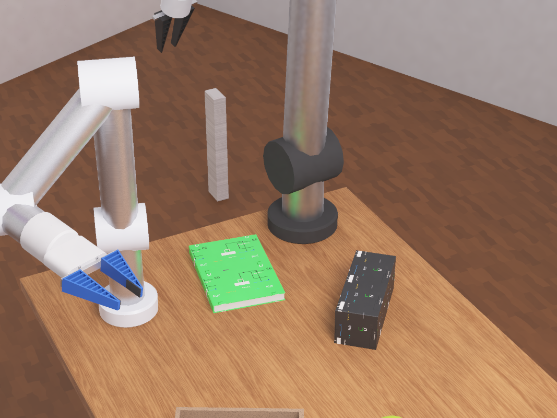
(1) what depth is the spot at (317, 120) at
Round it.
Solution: roughly 208 cm
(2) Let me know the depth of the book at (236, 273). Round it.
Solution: roughly 209 cm
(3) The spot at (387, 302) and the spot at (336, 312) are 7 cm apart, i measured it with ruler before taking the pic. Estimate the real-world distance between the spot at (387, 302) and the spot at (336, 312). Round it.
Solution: 7 cm
